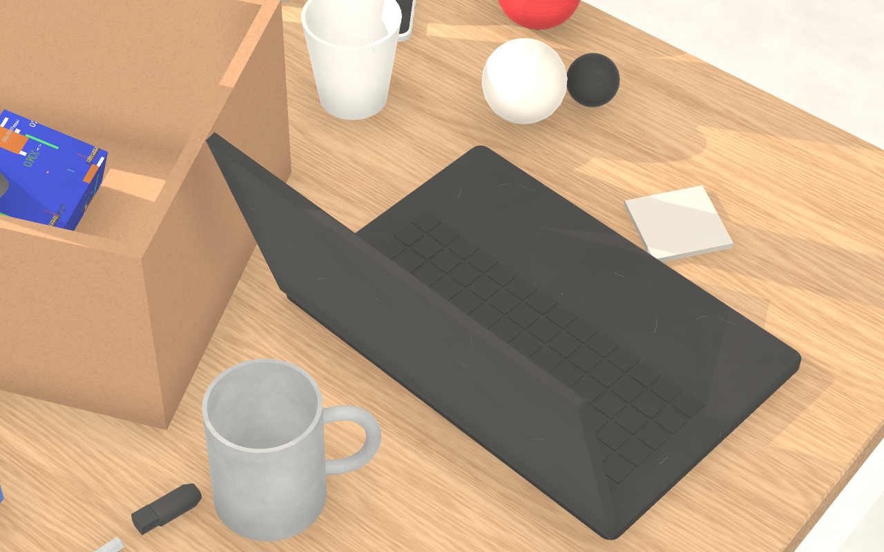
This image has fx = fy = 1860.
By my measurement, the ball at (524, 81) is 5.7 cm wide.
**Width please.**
From what you told me, 5.7 cm.

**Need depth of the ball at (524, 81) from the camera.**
It's 124 cm away.

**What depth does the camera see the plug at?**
104.7 cm from the camera.

